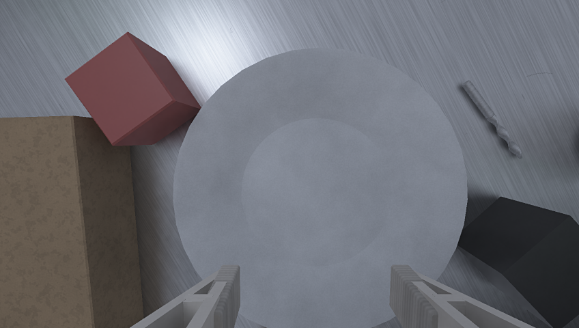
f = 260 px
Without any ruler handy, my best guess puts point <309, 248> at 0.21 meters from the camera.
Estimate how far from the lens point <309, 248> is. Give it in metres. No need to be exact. 0.18 meters
